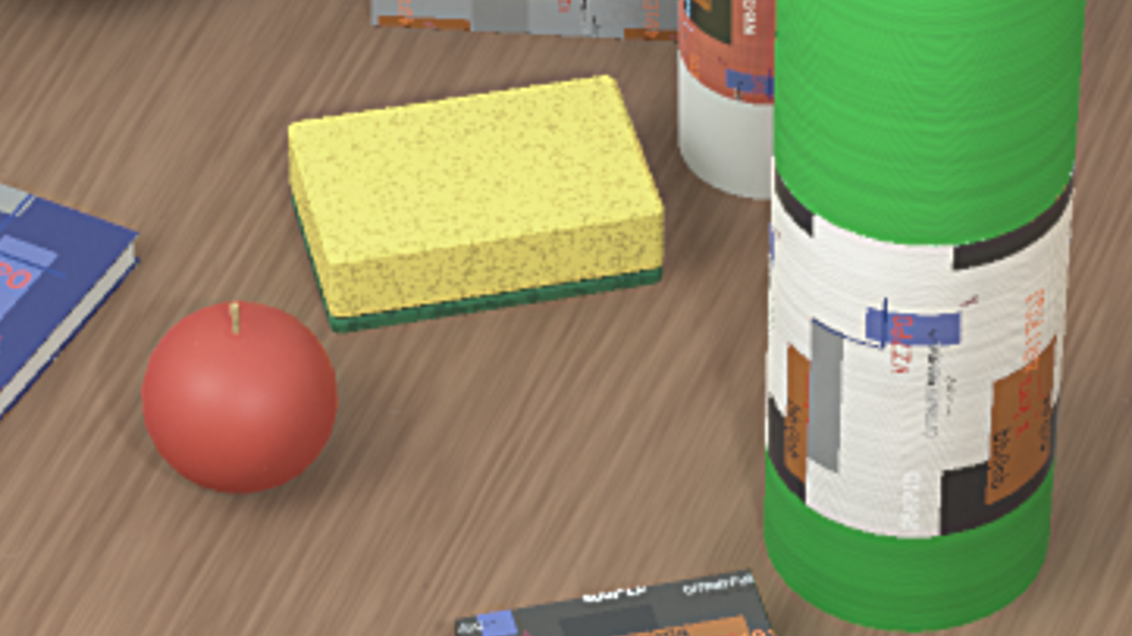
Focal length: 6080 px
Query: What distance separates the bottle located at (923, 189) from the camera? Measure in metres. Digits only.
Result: 1.72
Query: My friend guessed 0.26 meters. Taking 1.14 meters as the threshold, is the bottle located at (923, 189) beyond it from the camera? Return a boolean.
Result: True
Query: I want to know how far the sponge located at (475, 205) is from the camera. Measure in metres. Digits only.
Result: 1.93
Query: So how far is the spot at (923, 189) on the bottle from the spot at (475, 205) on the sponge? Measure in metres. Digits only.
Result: 0.25
